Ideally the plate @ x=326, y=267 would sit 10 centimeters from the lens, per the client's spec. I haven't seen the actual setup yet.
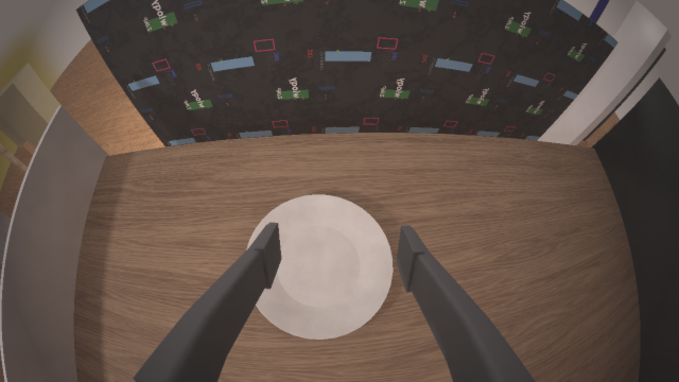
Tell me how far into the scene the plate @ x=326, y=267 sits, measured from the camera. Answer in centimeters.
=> Close to 40.3 centimeters.
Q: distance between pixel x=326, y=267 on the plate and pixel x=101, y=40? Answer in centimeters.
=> Estimated: 83.6 centimeters.
